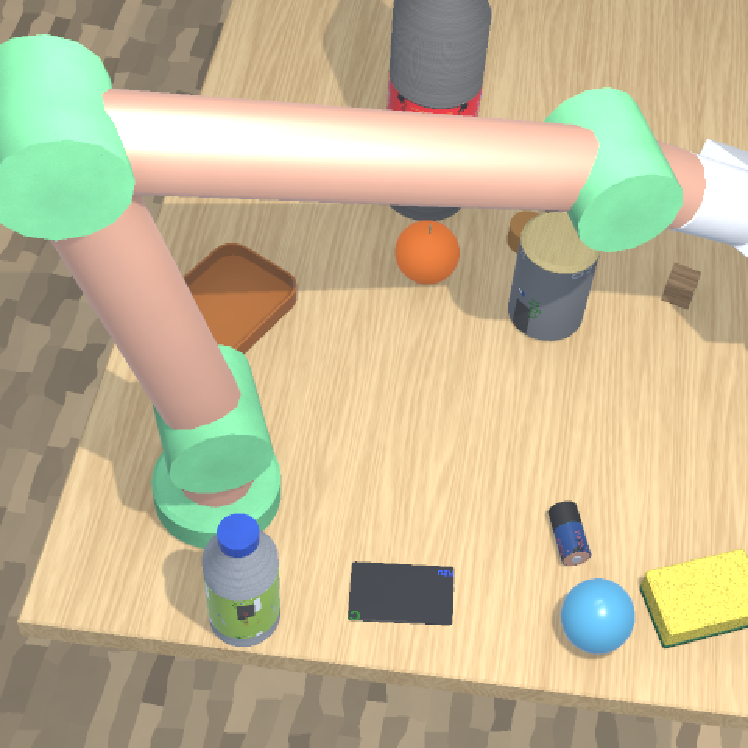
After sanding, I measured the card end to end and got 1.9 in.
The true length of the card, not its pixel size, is 1.9 in.
